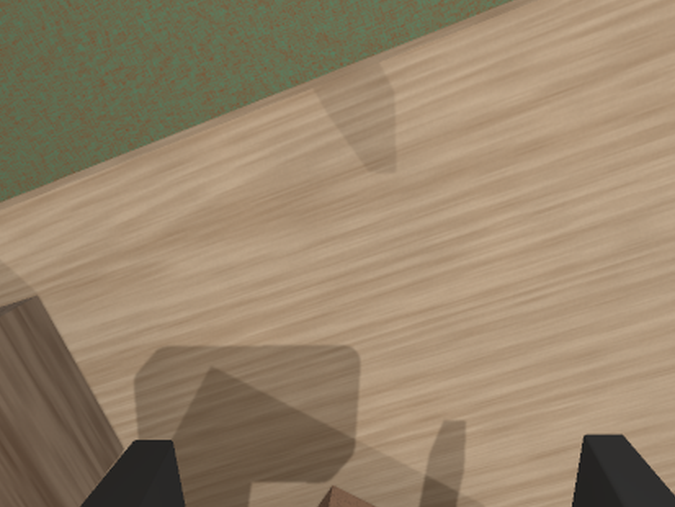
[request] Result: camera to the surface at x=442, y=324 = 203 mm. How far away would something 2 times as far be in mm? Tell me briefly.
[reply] That would be 406 mm.
